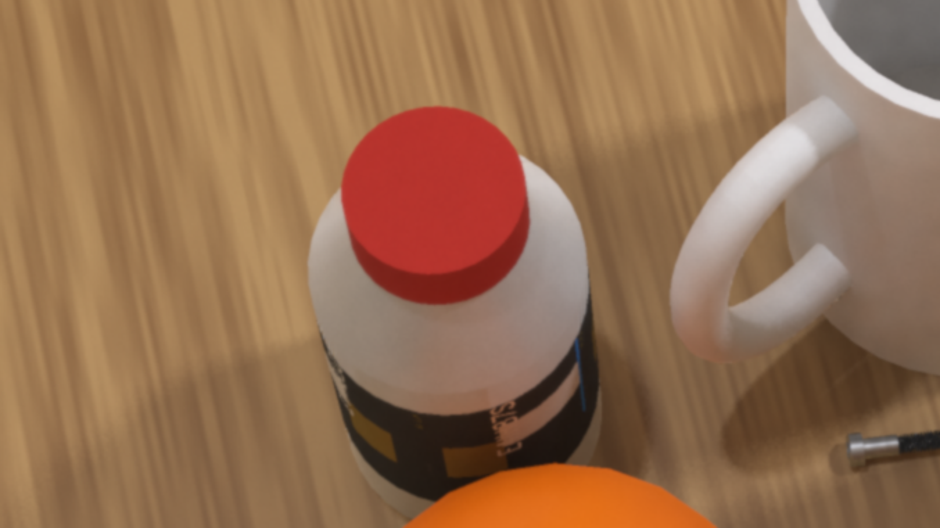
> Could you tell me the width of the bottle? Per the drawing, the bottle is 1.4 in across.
That's given as 1.4 in.
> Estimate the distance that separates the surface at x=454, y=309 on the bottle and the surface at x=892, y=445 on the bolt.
I get 3.4 in.
